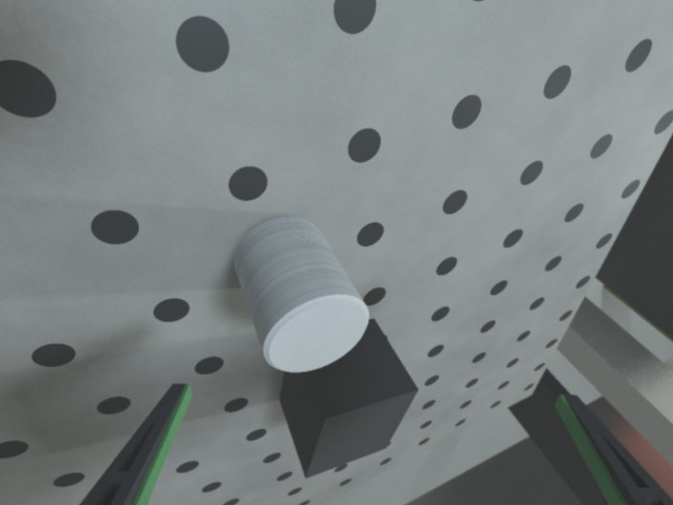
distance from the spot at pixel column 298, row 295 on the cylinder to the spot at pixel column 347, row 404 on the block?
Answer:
It's about 77 mm.
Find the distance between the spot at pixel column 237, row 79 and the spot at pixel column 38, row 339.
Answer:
roughly 113 mm
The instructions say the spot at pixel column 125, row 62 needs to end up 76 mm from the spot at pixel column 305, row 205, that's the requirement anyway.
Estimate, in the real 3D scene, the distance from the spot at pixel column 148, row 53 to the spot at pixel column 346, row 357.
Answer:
I'd say 146 mm.
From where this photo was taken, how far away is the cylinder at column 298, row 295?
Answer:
About 116 mm.
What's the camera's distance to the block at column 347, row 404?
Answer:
Depth: 170 mm.
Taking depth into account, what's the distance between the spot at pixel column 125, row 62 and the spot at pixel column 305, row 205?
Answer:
About 71 mm apart.
